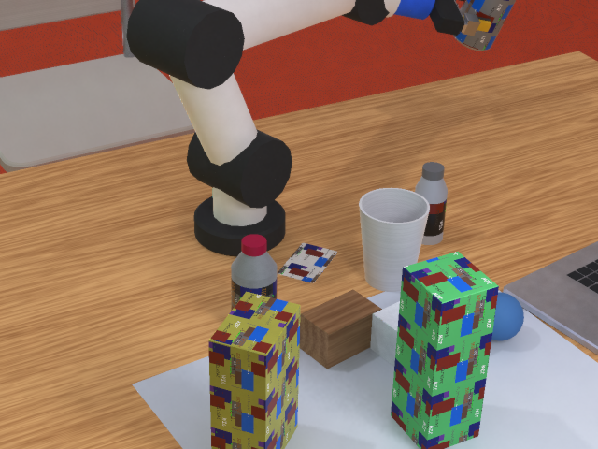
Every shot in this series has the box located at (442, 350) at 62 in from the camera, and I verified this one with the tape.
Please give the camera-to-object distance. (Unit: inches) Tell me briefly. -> The depth is 62 in.
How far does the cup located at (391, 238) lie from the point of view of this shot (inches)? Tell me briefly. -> 76.9 in.
